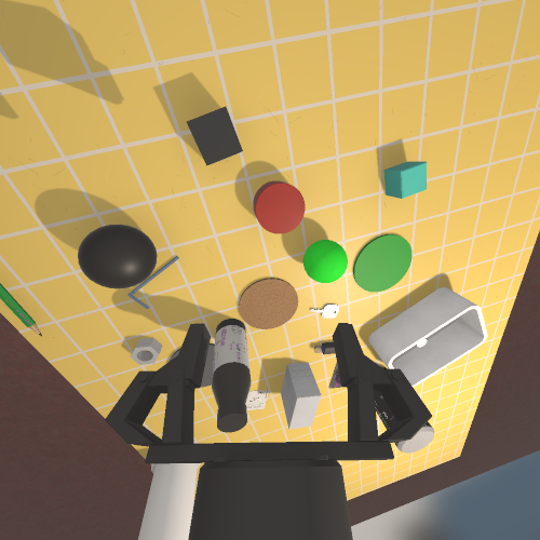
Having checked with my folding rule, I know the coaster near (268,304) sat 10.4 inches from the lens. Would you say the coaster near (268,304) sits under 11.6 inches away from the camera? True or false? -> true
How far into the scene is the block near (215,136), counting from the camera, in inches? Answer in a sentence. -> Seen from the camera, the block near (215,136) lies at a depth of 6.2 inches.
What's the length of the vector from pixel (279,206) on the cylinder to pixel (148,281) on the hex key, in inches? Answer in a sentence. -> A string stretched from pixel (279,206) on the cylinder to pixel (148,281) on the hex key would measure 5.9 inches.
